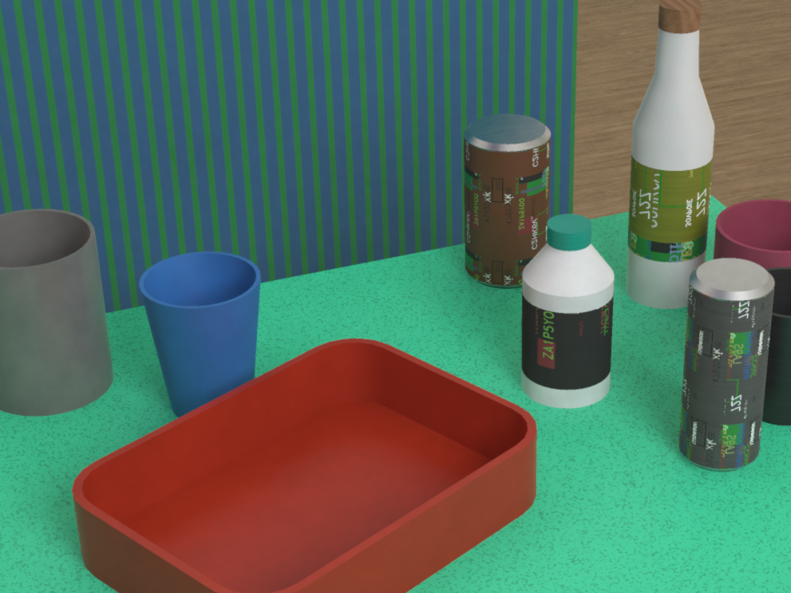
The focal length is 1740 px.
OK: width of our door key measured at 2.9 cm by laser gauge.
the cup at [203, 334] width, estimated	7.1 cm
